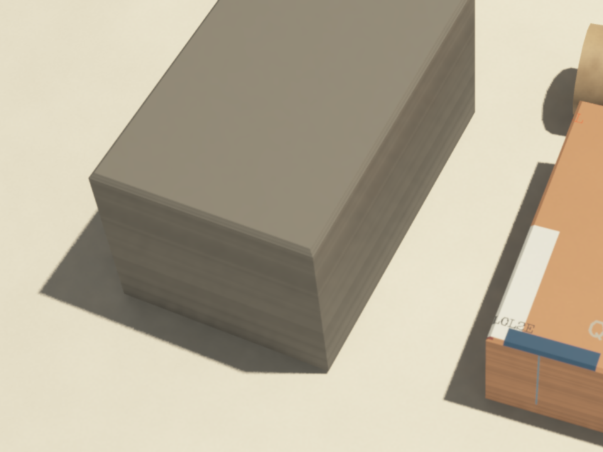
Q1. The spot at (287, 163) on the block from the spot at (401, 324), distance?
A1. Approximately 5.6 cm.

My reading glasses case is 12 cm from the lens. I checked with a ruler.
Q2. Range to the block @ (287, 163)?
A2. Approximately 35.6 cm.

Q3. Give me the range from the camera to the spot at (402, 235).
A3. Approximately 39.8 cm.

